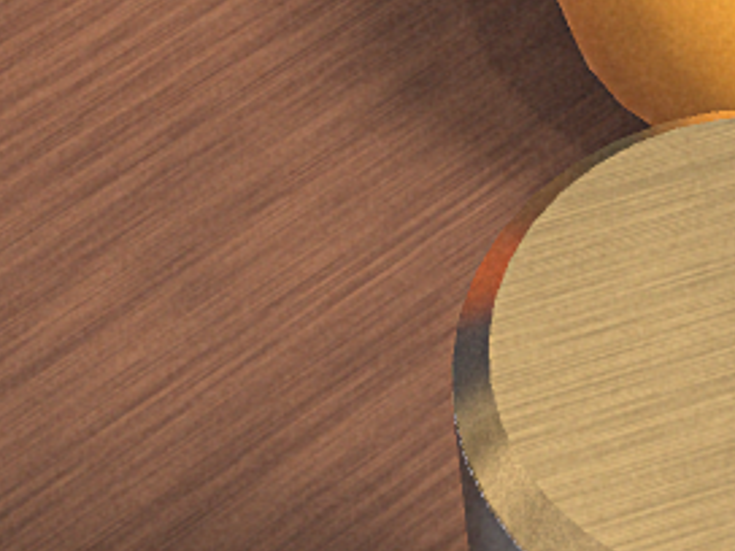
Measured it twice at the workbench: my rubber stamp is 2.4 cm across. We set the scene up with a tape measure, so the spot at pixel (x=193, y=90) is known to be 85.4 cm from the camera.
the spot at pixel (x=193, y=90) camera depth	85.4 cm
